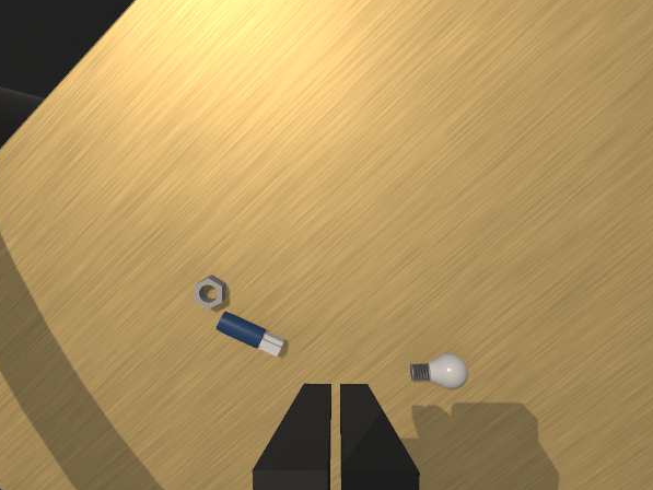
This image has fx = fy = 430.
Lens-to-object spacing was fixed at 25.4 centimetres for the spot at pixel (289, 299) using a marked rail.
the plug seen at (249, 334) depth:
24.6 centimetres
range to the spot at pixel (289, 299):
25.4 centimetres
